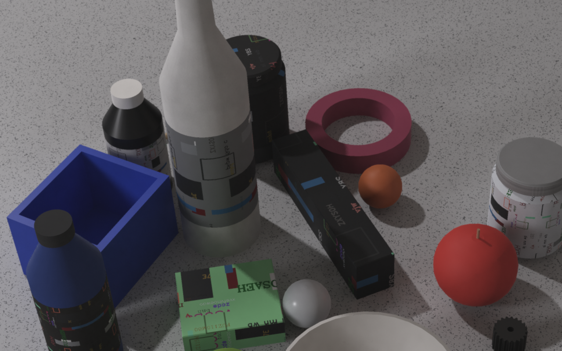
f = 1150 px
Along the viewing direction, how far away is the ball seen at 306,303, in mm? 992 millimetres.
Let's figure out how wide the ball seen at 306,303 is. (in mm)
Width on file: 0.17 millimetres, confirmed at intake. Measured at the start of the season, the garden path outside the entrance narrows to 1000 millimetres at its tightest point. It looks closer to 42 millimetres, so I'd double-check that 0.17 millimetres.
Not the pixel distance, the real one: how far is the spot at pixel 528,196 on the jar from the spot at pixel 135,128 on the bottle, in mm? 368 millimetres.
